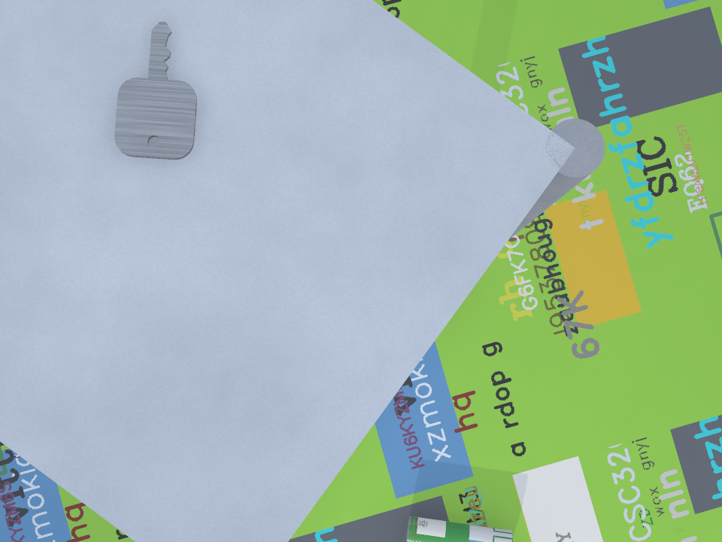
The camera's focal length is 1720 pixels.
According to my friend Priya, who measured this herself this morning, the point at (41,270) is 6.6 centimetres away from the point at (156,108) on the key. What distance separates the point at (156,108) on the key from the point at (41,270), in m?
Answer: 0.066
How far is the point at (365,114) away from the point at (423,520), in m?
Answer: 0.622
